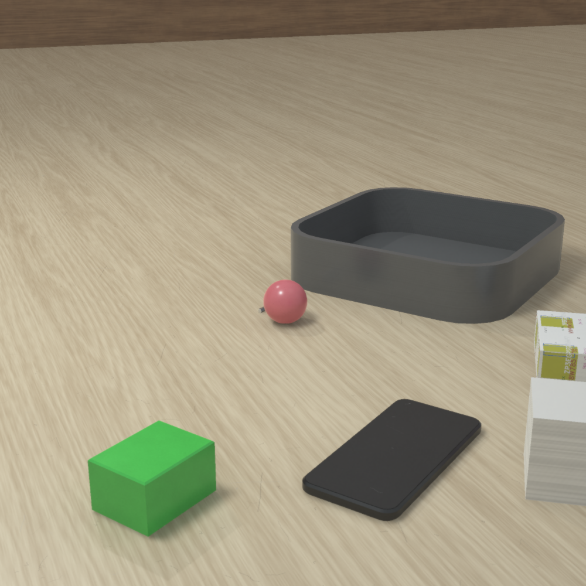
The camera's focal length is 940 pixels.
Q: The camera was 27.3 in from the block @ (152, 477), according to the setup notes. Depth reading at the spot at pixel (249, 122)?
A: 89.8 in
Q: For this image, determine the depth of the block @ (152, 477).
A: 27.3 in
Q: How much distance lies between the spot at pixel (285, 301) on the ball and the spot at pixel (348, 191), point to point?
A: 25.1 in
